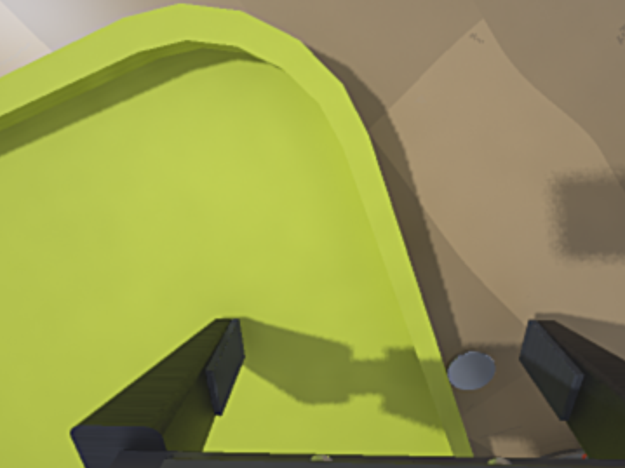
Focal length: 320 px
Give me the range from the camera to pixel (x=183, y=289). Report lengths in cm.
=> Approximately 11.3 cm.
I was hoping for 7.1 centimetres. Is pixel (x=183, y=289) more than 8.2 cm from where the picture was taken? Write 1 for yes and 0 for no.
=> 1
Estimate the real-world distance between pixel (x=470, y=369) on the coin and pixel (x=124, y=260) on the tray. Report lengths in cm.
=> Approximately 12.9 cm.
